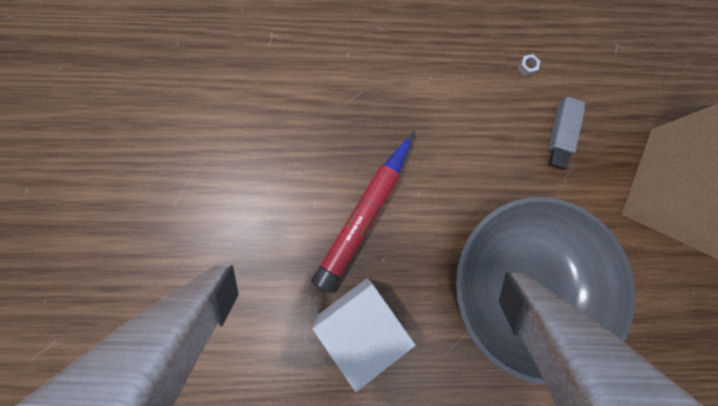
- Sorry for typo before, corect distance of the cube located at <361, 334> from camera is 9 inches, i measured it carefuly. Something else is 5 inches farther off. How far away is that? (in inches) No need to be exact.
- That would be 14 inches.
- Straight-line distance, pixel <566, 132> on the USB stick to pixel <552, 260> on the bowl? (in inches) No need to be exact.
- I get 4 inches.
